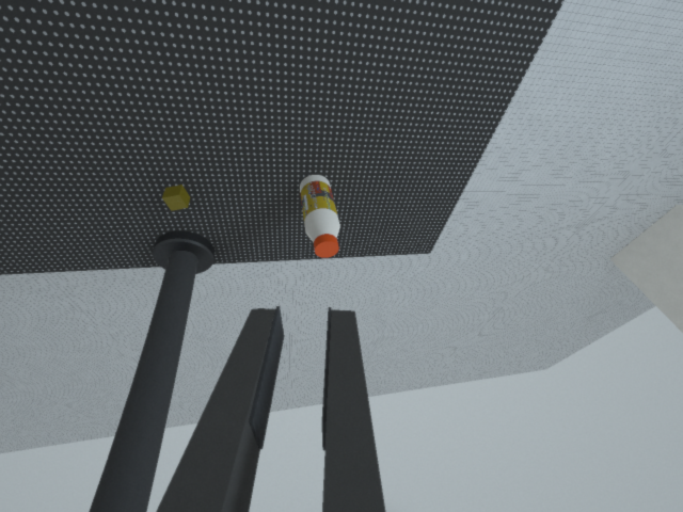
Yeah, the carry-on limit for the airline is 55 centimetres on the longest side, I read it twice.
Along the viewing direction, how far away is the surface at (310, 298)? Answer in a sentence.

The z-distance from the camera to the surface at (310, 298) is 219.2 centimetres.

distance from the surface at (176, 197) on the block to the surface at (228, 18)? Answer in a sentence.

Between the surface at (176, 197) on the block and the surface at (228, 18), the distance is 21.6 centimetres.

